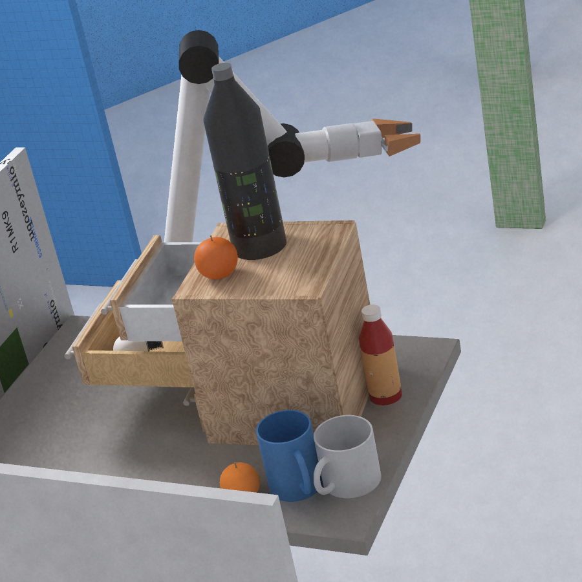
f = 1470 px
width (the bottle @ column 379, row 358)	0.05 m.
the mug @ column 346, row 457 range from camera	2.16 m.
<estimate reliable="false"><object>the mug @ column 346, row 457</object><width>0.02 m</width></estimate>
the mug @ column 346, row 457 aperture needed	0.09 m.
